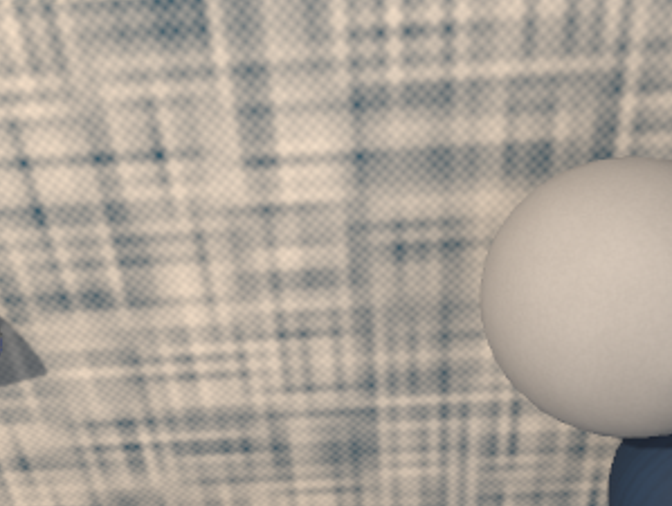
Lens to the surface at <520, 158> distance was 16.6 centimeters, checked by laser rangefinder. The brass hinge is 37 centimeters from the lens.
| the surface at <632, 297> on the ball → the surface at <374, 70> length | 8.3 centimeters. |
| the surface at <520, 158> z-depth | 16.6 centimeters. |
